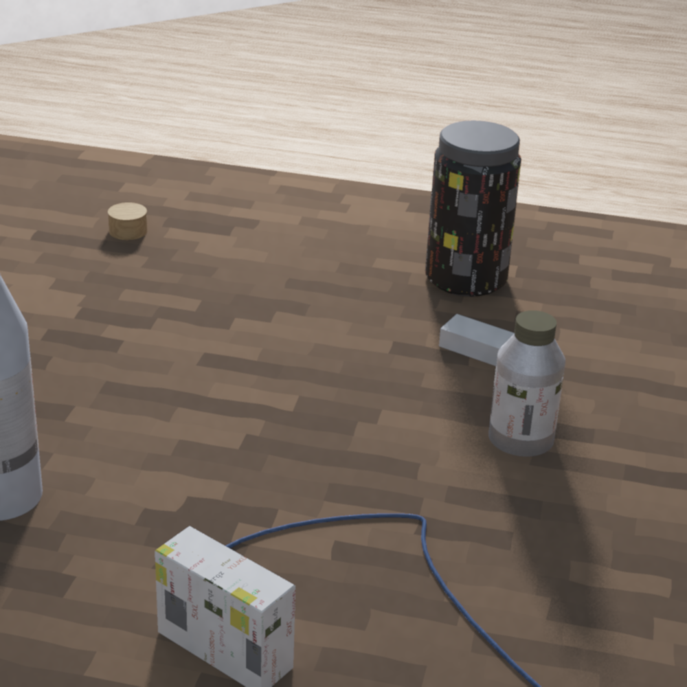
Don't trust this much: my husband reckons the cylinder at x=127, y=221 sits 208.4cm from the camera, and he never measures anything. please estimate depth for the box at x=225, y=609 roughly 83.9cm
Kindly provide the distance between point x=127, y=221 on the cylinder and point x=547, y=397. roughly 48.5cm
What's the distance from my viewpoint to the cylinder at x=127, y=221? roughly 133.8cm
